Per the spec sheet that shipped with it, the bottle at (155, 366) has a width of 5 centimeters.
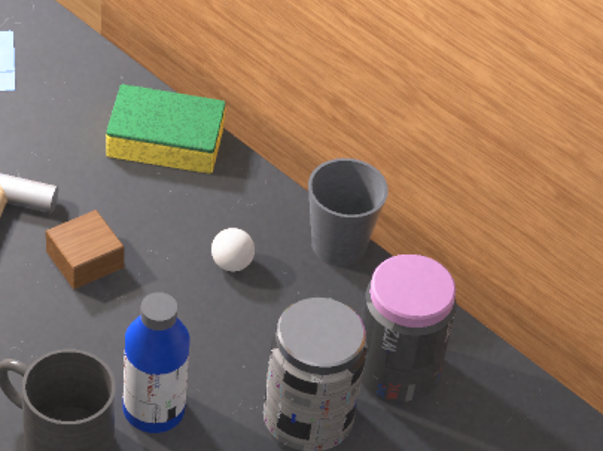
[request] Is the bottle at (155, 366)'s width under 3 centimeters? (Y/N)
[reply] N.
